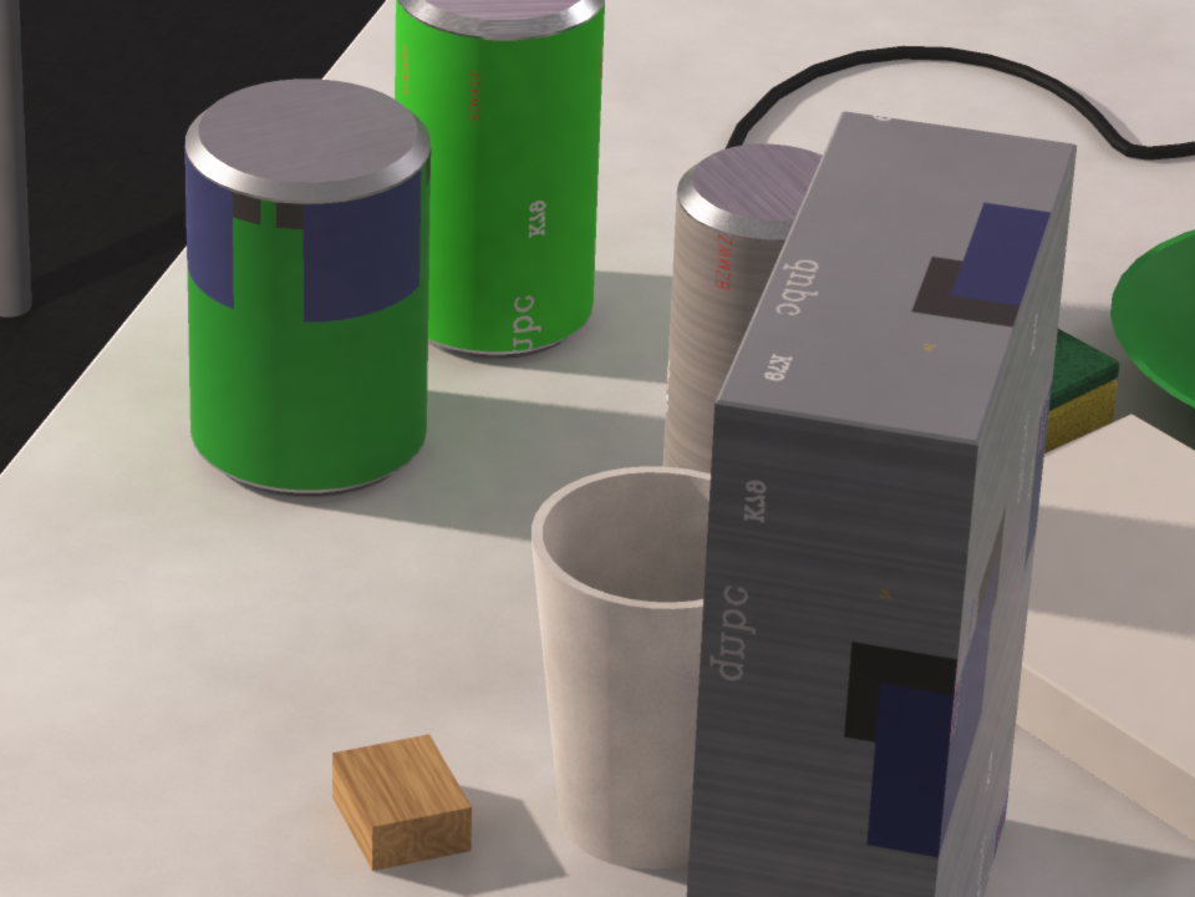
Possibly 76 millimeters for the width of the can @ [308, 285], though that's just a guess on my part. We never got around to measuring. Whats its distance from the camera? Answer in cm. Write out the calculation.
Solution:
Actual span ≈ 7.3 cm
Endpoints: (188, 287), (428, 287)
Span in pixels = 428 - 188 = 240 px
Focal length ≈ 4290 px
Distance = focal length * actual span / span in pixels = 4290 * 7.3 / 240 = 130.5 cm
